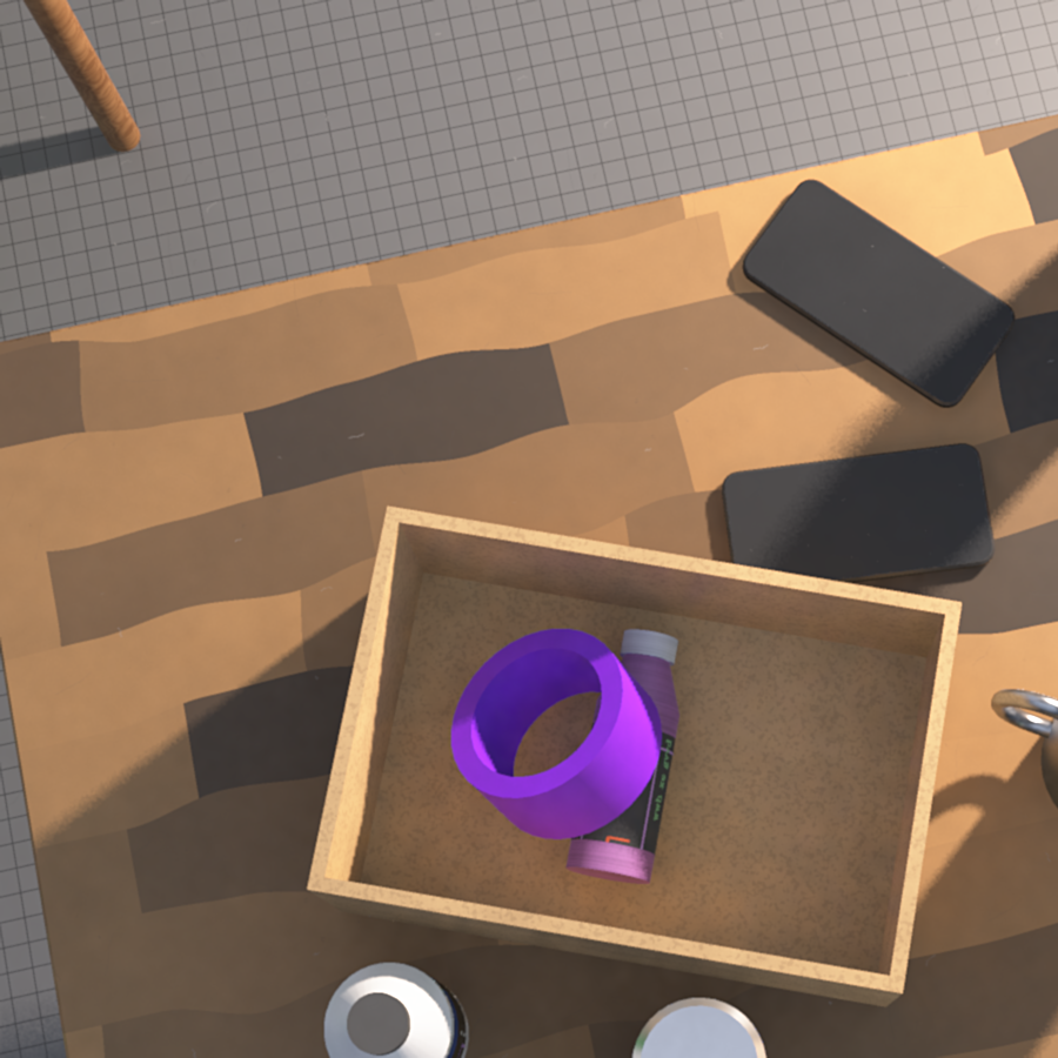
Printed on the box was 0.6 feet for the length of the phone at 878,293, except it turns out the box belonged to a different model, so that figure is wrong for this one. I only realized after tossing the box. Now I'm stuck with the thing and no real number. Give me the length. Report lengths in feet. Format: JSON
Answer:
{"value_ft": 0.5}
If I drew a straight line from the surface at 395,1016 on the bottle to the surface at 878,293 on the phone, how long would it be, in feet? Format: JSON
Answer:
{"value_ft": 1.6}
